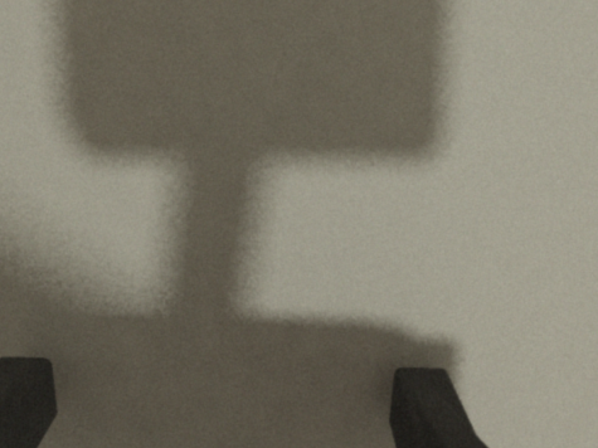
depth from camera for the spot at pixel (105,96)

approximately 9.7 cm

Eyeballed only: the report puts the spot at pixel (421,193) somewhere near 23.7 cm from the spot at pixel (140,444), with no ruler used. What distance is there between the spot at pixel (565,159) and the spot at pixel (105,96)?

approximately 8.5 cm

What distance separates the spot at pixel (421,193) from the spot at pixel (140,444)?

approximately 7.7 cm

